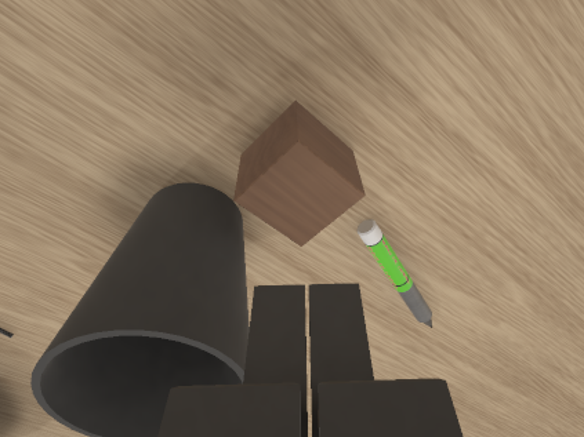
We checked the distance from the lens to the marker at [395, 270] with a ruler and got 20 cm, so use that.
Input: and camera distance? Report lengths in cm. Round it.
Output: From what you told me, 20 cm.
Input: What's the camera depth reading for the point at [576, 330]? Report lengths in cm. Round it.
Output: The camera is 25 cm from the point at [576, 330].
